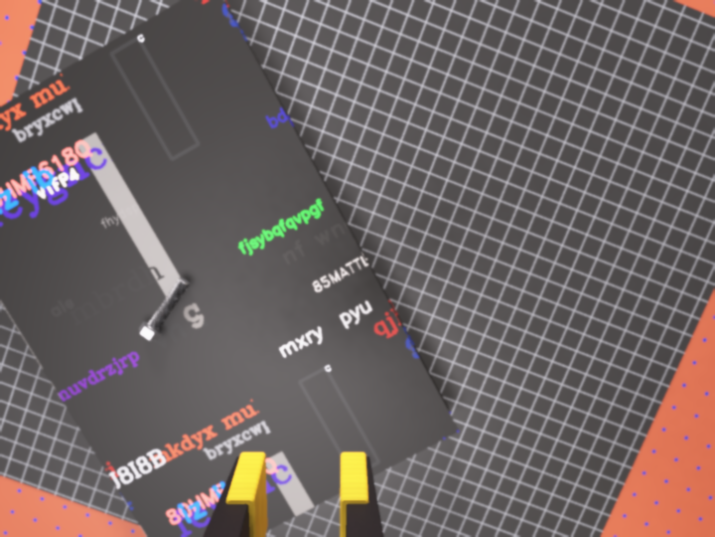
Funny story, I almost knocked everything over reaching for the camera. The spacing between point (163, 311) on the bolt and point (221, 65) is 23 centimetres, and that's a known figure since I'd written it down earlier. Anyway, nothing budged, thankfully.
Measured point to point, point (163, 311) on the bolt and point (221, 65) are 23 centimetres apart.
